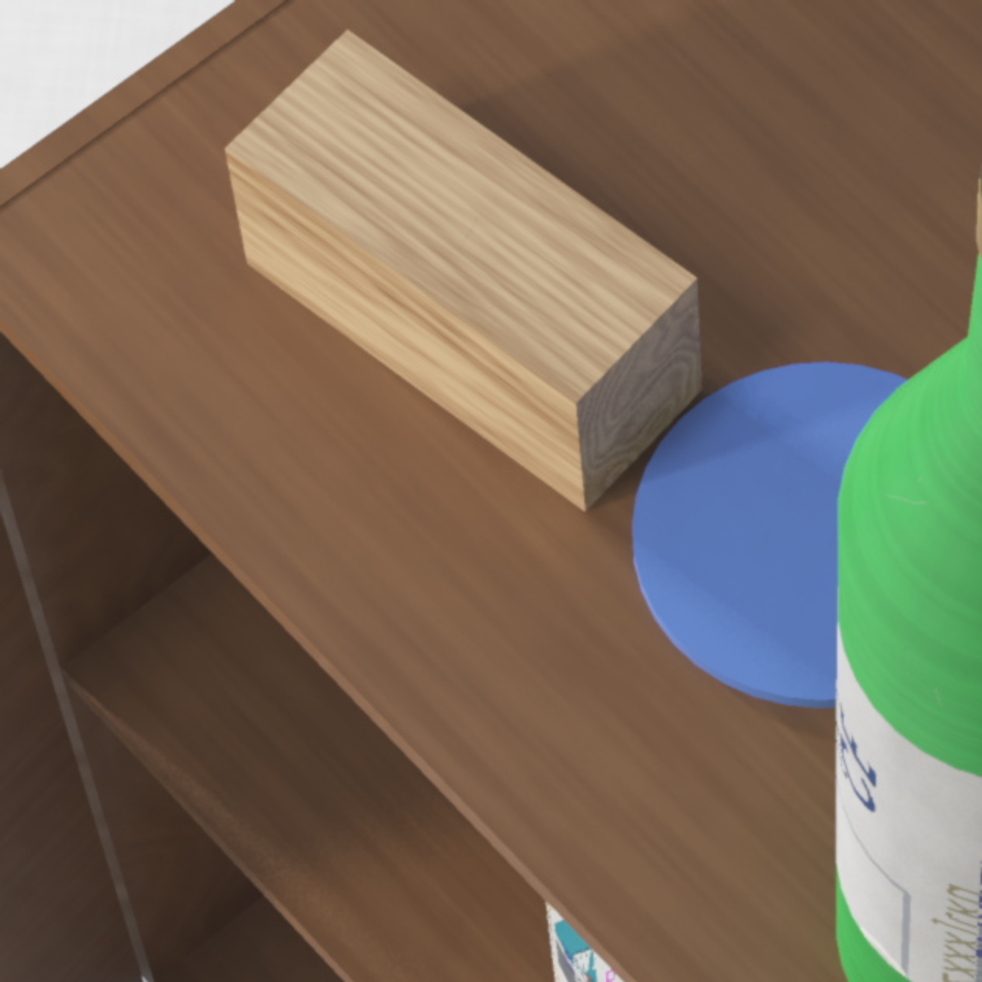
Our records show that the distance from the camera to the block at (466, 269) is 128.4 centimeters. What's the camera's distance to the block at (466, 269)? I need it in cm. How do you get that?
Distance ≈ 128.4 cm (from the question)
So the depth is 128.4 cm.
